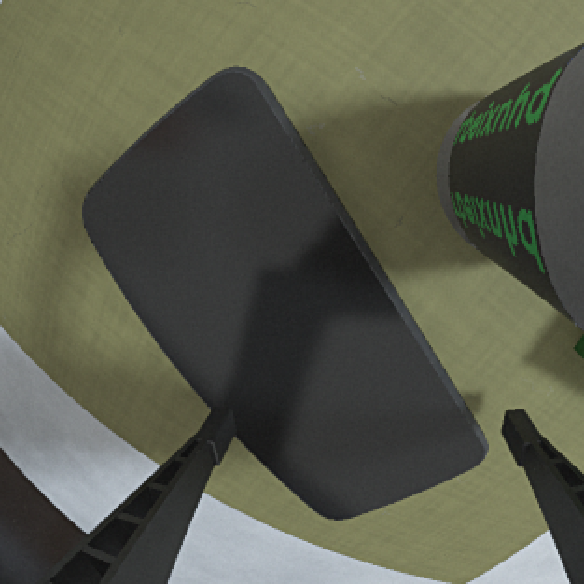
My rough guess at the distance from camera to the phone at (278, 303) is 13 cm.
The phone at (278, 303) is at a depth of 10 cm.
